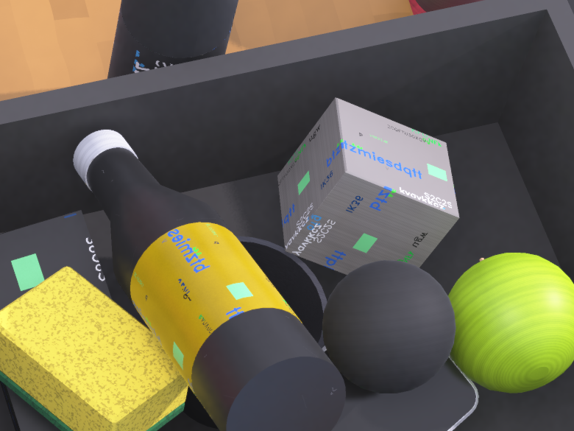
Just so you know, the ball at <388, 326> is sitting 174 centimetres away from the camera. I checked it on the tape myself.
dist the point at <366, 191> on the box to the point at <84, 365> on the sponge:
25 centimetres
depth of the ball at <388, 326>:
174 centimetres
